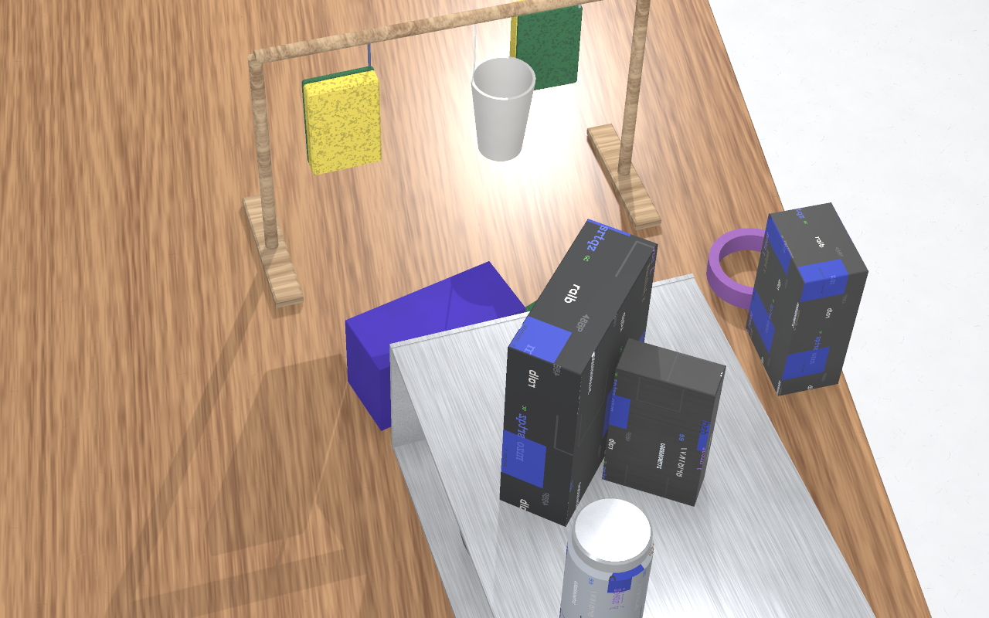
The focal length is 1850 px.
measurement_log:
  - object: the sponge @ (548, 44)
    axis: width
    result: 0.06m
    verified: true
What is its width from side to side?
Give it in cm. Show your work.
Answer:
Actual span ≈ 6.0 cm (your figure)
No estimate is needed, so the answer is 6.0 cm.
